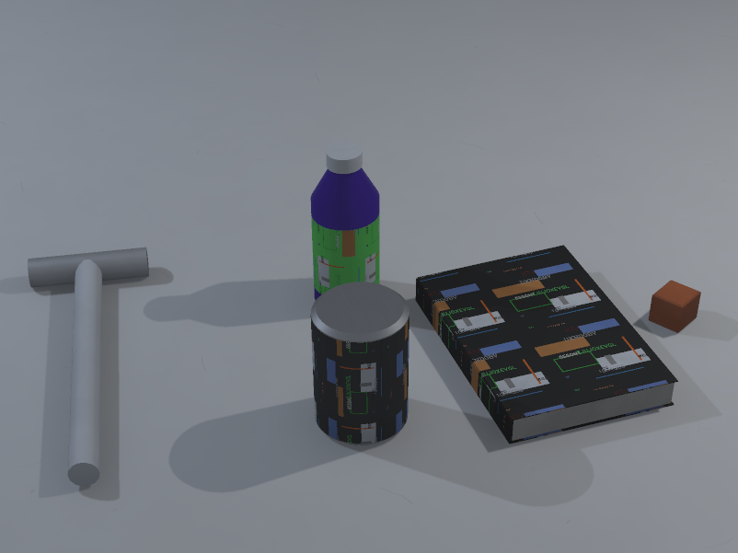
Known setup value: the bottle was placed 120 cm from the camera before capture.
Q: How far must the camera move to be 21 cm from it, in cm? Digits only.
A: 99
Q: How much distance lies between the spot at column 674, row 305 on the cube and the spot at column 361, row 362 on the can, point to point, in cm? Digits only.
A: 30.8
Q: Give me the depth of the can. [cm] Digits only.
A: 106.9
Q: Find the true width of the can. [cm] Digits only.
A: 7.3
